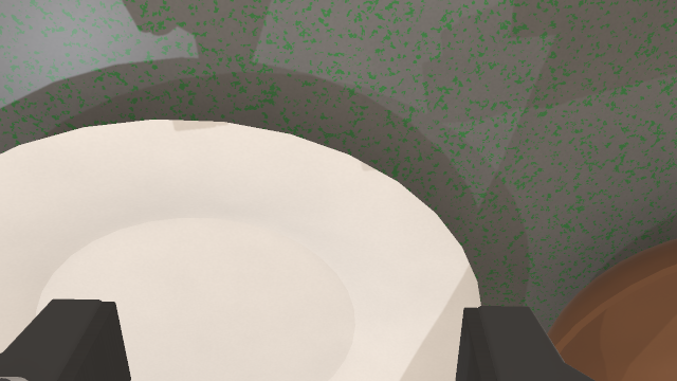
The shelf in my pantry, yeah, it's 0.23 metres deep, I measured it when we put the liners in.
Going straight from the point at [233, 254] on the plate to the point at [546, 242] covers 0.095 metres.
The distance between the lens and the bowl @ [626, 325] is 0.216 metres.
